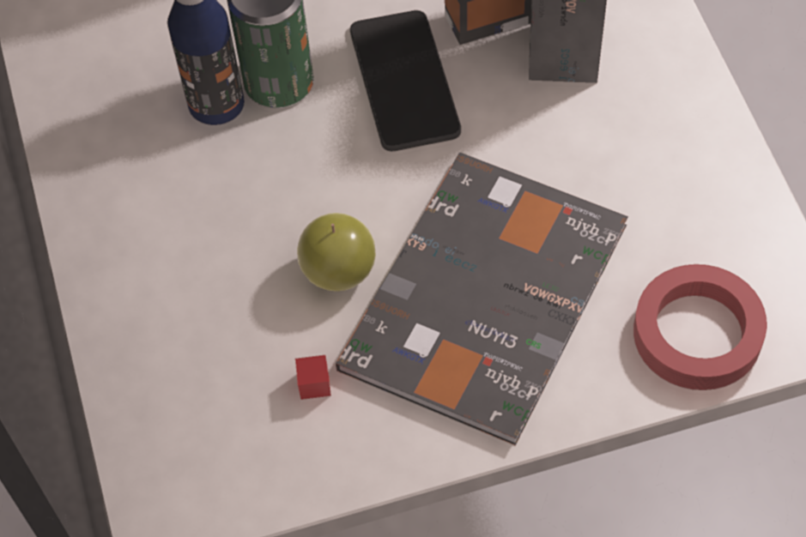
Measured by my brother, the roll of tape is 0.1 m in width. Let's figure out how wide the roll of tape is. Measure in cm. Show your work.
Actual size ≈ 10.0 cm (your figure)
Answer: 10.0 cm
